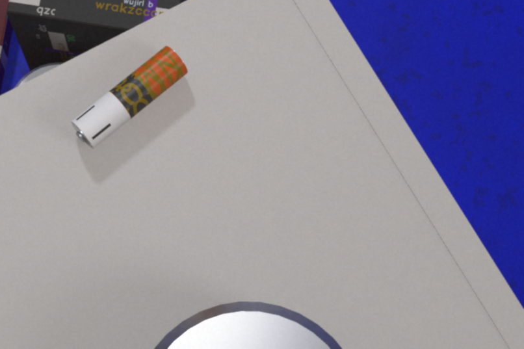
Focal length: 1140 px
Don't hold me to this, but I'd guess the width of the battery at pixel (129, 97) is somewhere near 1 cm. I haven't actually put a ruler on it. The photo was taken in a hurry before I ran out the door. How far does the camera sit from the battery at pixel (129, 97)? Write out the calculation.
True span ≈ 1.4 cm
Opposite edges: (118, 84), (140, 111)
Apparent span = √((140 - 118)² + (111 - 84)²) = 35 px
Distance from the camera = focal length × true span / apparent span = 1140 × 1.4 / 35 = 45.6 cm
